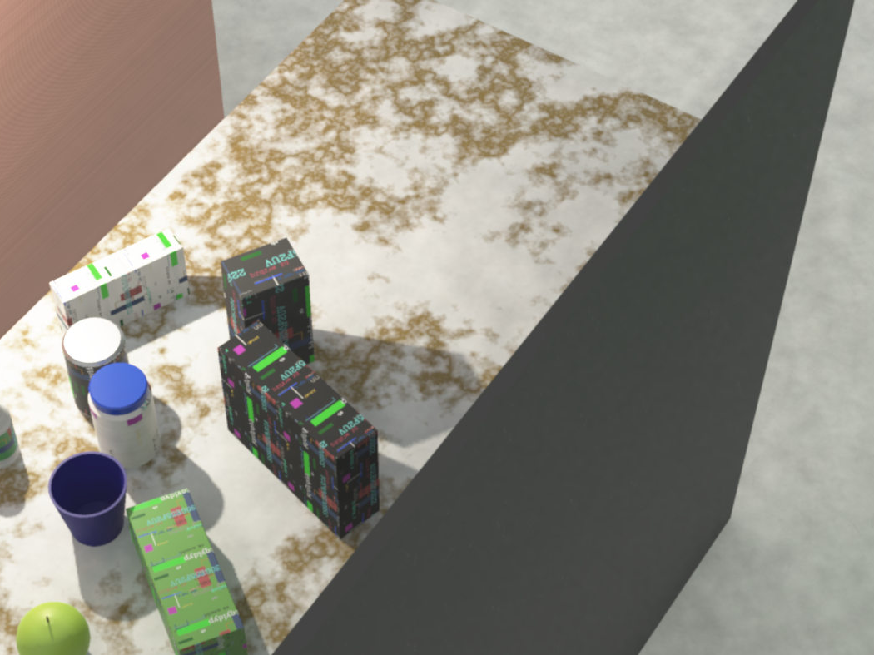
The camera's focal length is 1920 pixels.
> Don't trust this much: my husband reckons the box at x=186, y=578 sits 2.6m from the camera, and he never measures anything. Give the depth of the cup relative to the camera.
about 2.24m
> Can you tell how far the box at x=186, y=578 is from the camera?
about 2.11m
